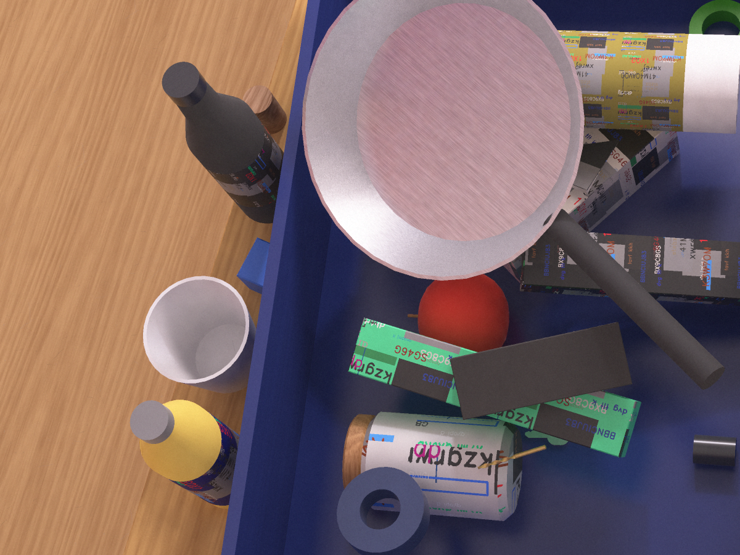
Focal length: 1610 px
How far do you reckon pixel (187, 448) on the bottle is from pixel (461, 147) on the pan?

approx. 0.32 m

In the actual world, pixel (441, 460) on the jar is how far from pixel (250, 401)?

approx. 0.15 m

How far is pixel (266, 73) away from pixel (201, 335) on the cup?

approx. 1.19 m

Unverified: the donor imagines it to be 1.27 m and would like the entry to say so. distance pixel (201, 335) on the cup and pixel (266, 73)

approx. 1.19 m

